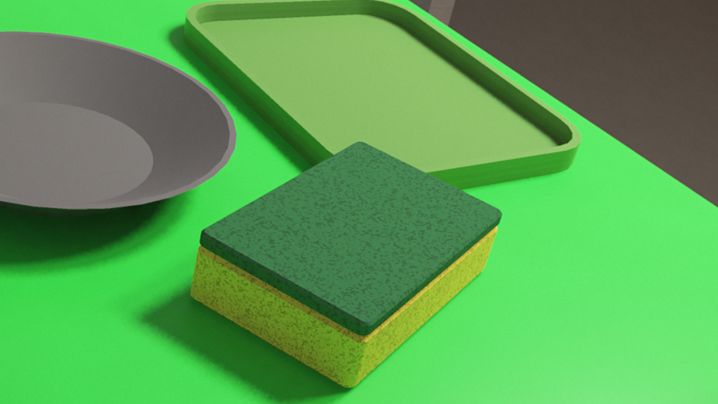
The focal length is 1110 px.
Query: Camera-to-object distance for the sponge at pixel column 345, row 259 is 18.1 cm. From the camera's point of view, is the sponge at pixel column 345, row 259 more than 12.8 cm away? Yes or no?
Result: Yes.
